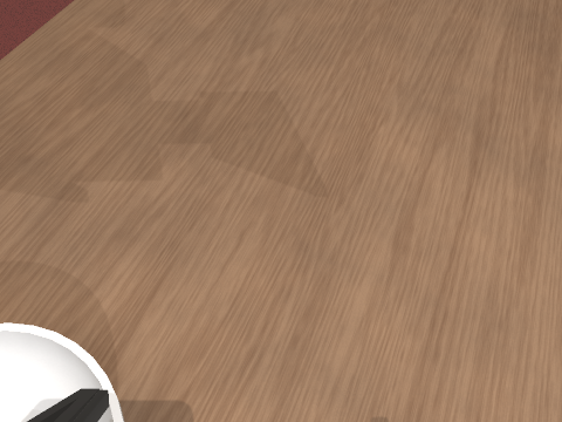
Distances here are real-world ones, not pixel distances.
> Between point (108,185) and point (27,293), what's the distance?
~70 millimeters.
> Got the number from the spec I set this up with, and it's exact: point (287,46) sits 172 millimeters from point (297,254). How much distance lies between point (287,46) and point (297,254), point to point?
172 millimeters.
